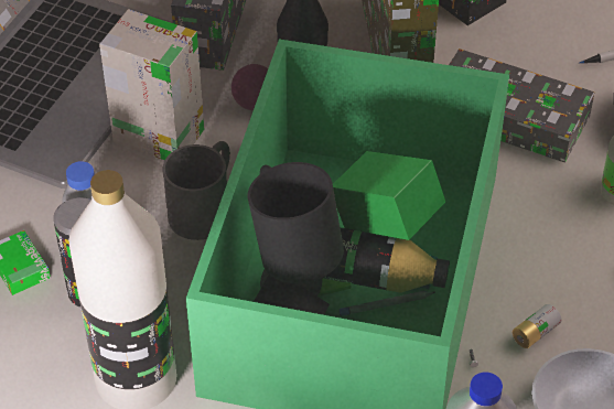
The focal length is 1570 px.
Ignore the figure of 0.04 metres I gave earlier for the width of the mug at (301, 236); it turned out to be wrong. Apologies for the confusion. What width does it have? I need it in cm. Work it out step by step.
Distance from the camera ≈ 157.9 cm
Edges: (255, 229), (336, 214)
Span in the image = √((336 − 255)² + (229 − 214)²) = 82 px
Physical span = distance from the camera × span in the image ÷ focal length = 157.9 × 82 ÷ 1570 = 8.2 cm
